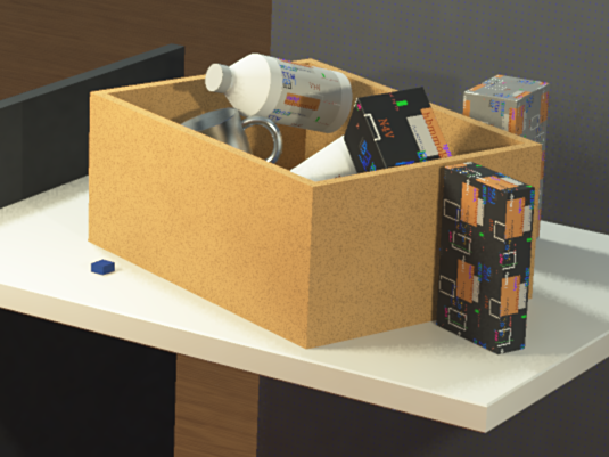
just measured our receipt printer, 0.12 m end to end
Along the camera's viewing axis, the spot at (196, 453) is 4.88 m out.
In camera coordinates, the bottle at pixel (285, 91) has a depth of 3.18 m.
